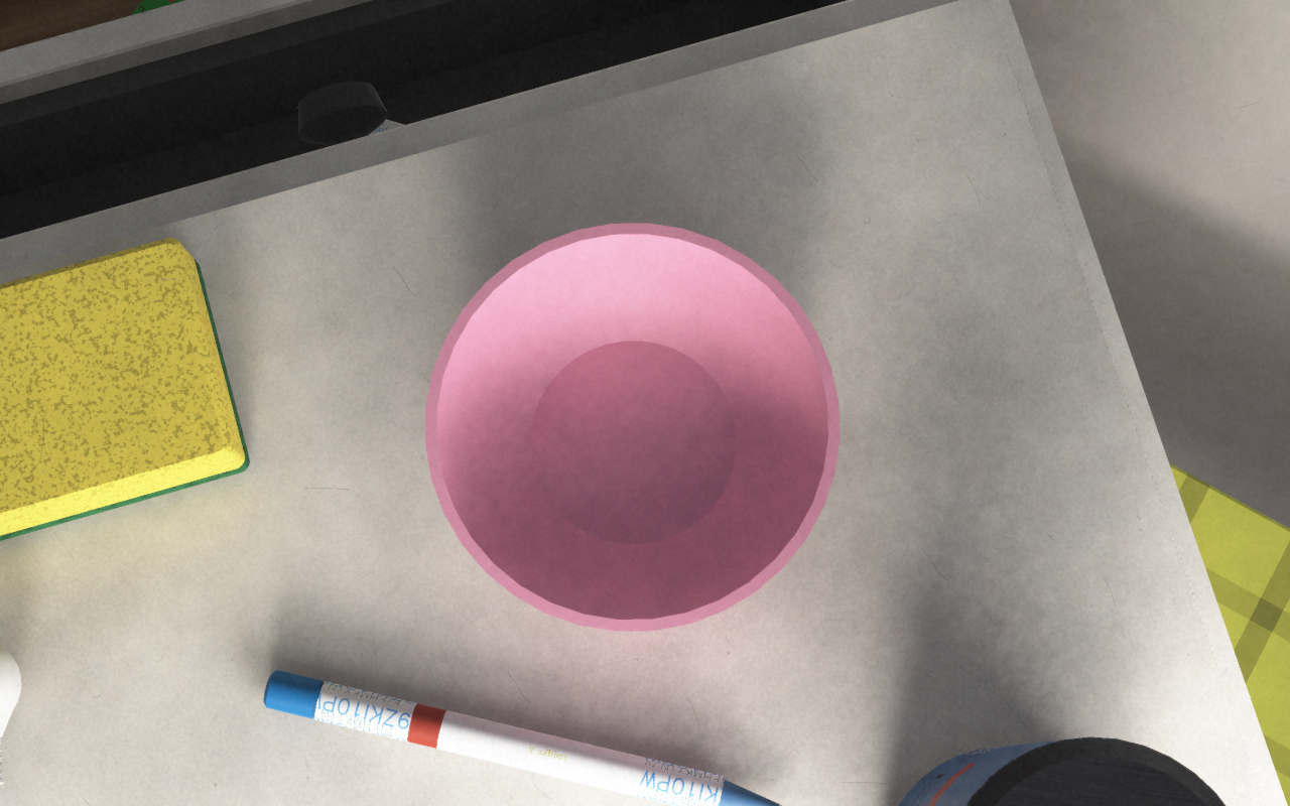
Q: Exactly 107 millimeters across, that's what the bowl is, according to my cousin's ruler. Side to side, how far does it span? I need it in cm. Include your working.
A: Actual size = 10.7 cm (from the question)
There's nothing to calculate: the width is 10.7 cm.
